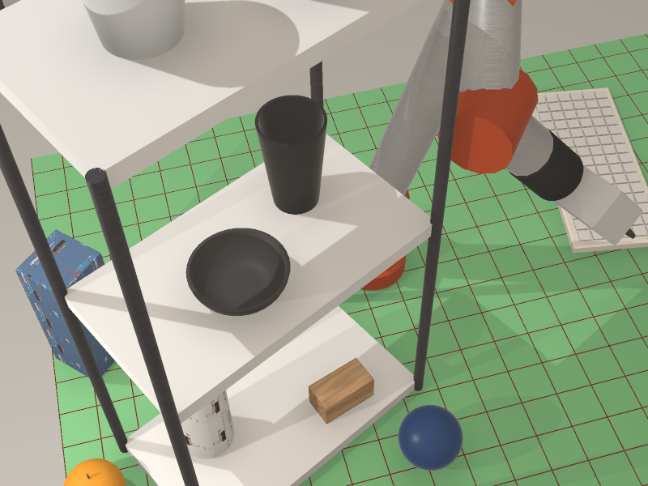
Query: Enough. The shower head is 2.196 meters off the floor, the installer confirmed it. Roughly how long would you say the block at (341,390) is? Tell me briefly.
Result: 0.075 meters end to end.
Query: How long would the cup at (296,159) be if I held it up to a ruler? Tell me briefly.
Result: Around 0.116 meters long.
